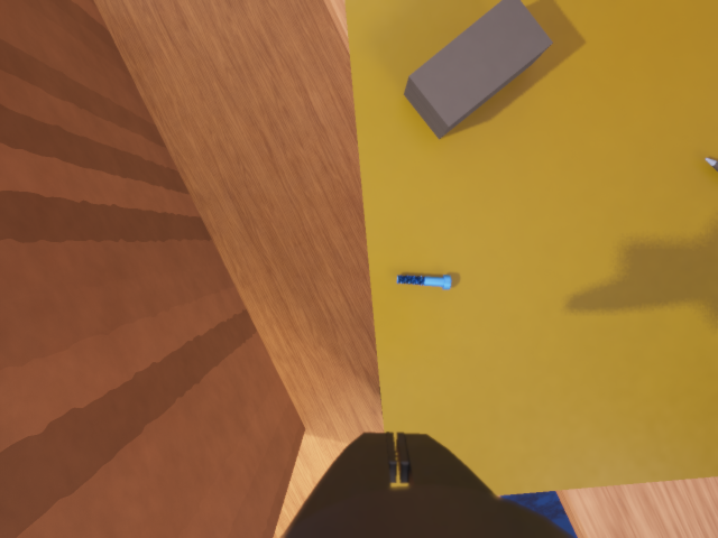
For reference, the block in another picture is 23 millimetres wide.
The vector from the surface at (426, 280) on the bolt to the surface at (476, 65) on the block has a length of 105 millimetres.
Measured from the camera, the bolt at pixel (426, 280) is 274 millimetres away.
